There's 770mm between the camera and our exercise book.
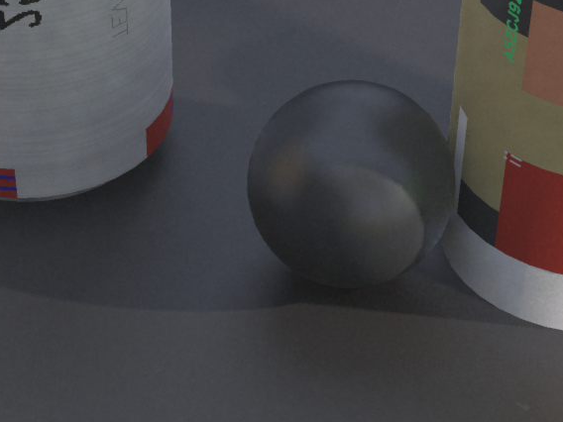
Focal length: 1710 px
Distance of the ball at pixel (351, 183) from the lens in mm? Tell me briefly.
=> The camera sees the ball at pixel (351, 183) at a depth of 331mm.
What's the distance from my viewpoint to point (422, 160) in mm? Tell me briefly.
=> Measured from the camera, point (422, 160) is 336mm away.
